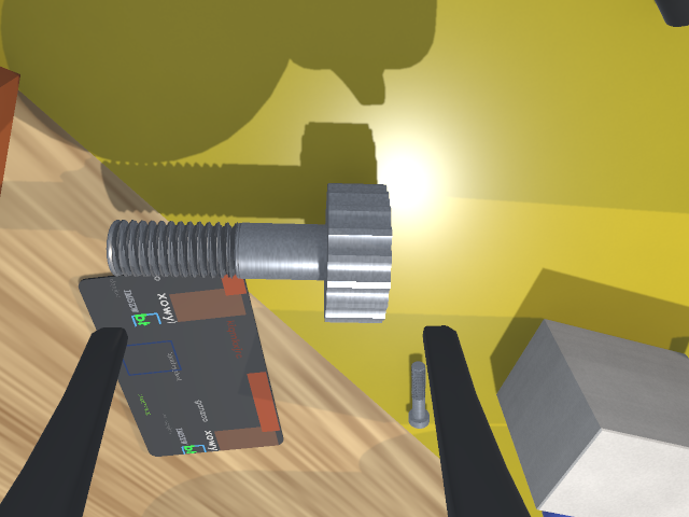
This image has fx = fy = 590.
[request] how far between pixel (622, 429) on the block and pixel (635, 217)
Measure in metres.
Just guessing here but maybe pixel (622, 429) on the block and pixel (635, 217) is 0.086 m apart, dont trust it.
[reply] 0.064 m.
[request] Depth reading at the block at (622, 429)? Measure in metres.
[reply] 0.165 m.
